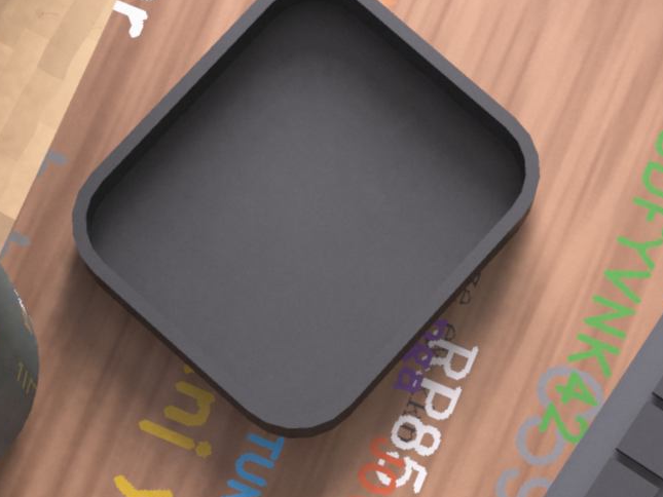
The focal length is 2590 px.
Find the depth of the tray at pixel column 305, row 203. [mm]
752 mm
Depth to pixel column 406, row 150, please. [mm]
756 mm
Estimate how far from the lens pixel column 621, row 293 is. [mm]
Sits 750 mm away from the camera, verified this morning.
750 mm
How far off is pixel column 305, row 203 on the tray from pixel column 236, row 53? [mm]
49 mm
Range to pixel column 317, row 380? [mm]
741 mm
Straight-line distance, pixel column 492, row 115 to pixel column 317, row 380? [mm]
91 mm
